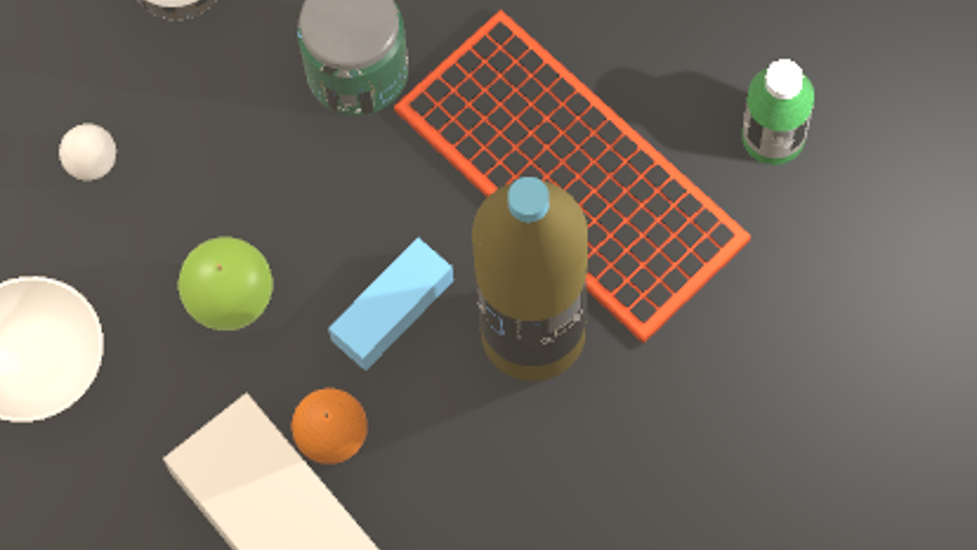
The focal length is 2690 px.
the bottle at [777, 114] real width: 0.05 meters
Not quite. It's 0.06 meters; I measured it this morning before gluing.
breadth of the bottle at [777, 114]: 0.06 meters
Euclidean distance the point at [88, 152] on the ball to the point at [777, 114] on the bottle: 0.66 meters
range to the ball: 2.6 meters
